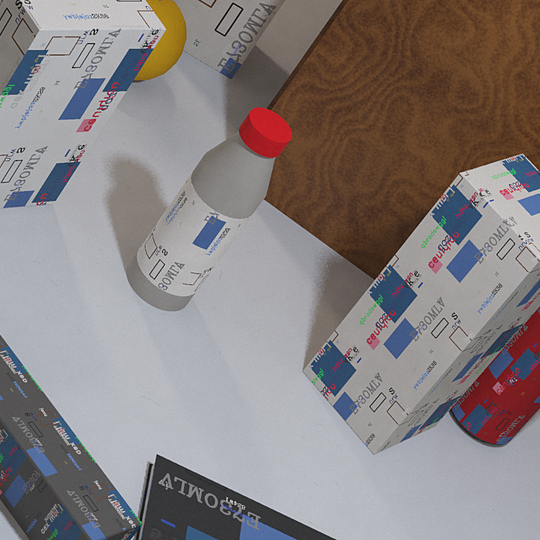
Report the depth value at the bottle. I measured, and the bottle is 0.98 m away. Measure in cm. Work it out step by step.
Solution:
Distance from the camera = 98.0 cm (as stated)
Answer: 98.0 cm
